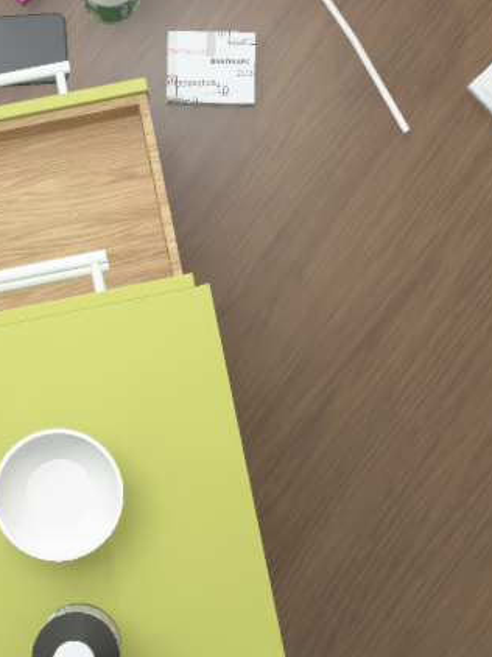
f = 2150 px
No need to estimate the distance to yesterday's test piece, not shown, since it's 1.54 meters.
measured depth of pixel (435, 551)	2.09 meters
